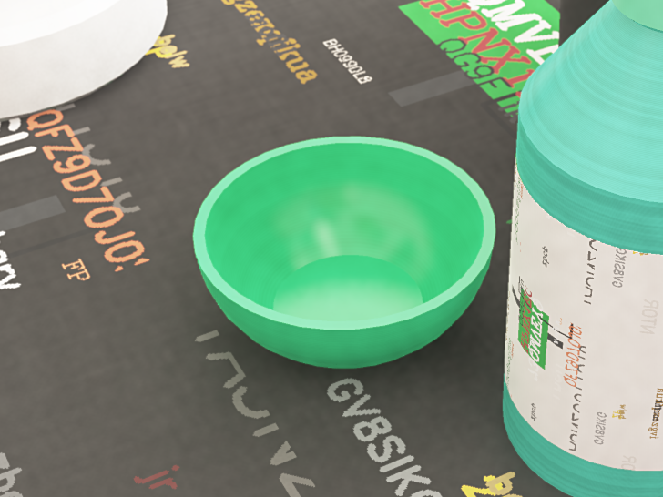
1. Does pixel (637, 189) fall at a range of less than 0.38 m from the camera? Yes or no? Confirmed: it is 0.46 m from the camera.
No
